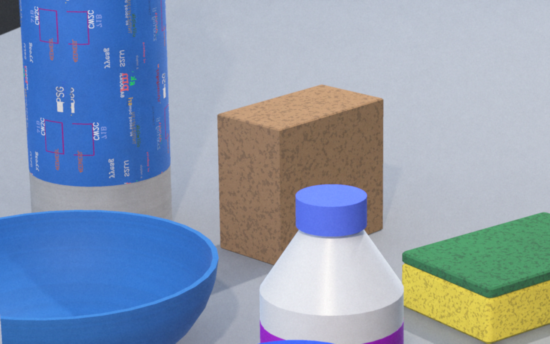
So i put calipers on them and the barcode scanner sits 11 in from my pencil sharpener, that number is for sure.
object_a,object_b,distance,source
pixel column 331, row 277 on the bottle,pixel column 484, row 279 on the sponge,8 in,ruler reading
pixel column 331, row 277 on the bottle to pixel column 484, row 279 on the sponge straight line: 8 in.
